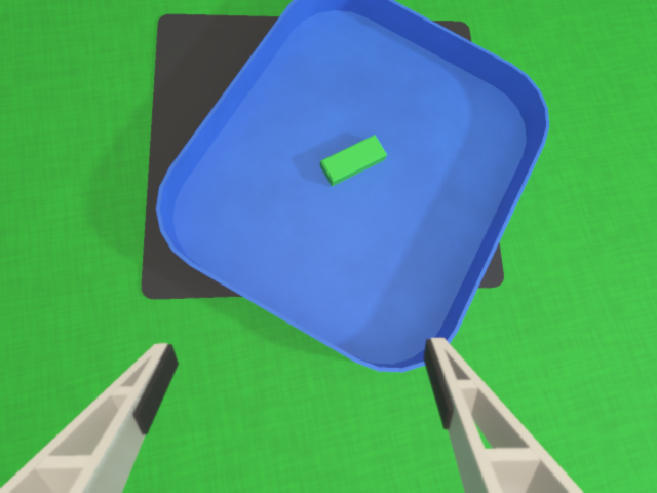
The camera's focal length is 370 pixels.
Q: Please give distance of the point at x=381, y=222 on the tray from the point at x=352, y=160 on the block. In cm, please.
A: 5.9 cm
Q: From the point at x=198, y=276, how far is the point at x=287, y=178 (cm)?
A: 11.3 cm
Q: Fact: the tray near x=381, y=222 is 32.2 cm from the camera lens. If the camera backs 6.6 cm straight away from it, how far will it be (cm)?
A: 38.8 cm
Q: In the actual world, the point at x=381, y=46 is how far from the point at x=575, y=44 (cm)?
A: 20.7 cm
